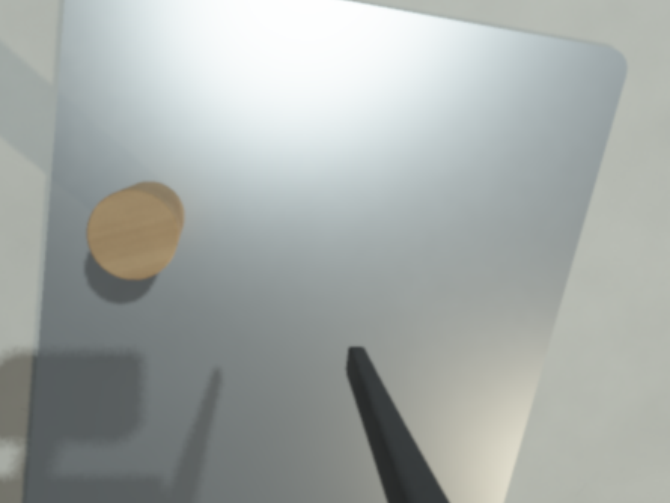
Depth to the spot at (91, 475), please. 9.4 in
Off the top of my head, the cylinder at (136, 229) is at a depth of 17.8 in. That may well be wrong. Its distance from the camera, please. 6.6 in
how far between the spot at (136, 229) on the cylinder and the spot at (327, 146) 4 in
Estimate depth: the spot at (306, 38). 9 in
